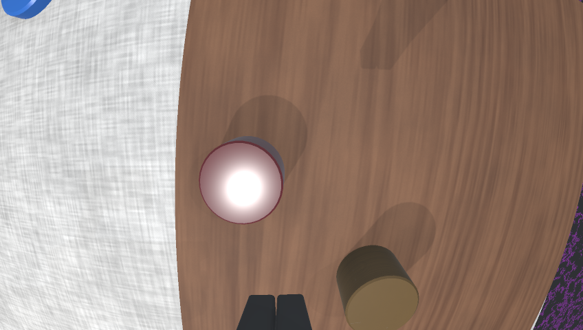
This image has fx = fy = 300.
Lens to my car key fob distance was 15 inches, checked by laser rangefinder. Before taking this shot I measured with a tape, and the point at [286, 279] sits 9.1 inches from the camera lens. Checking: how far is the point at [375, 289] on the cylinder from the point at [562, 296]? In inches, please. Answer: 64.2 inches.
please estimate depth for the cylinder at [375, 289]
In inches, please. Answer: 7 inches.
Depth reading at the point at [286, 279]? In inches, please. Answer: 9.1 inches.
